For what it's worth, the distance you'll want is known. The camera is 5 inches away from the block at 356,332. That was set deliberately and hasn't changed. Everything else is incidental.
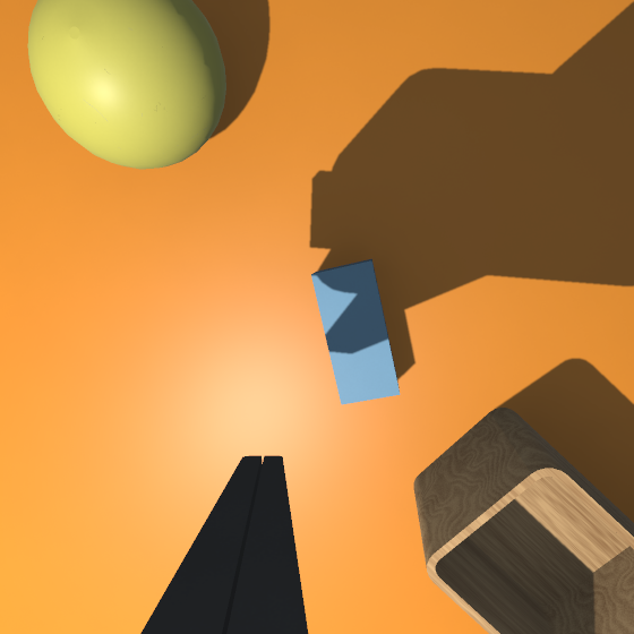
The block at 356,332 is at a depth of 5 inches.
